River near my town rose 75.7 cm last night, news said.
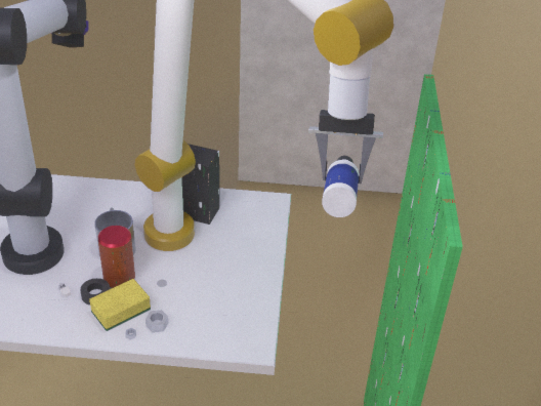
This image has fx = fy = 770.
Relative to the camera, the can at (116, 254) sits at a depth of 151.6 cm.
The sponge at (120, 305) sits 149.7 cm from the camera.
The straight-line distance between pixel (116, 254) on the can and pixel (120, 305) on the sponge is 9.9 cm.
